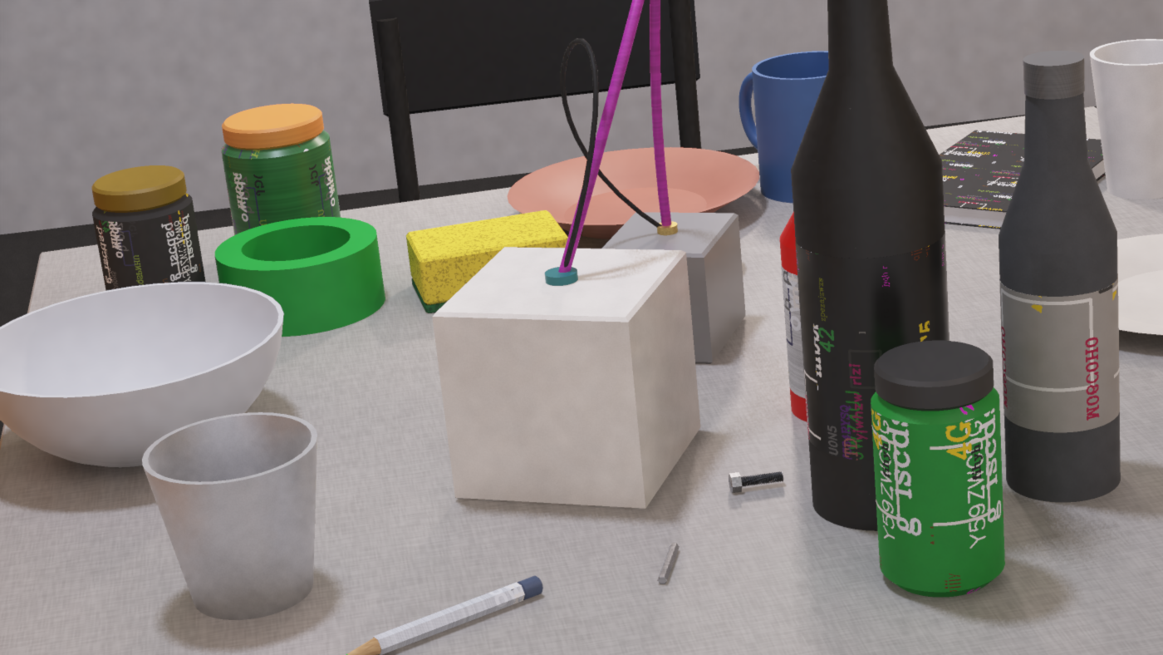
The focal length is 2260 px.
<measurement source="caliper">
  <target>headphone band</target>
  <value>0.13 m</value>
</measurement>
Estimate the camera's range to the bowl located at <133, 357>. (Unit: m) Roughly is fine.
1.44
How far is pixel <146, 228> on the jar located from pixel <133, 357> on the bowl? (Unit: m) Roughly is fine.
0.11
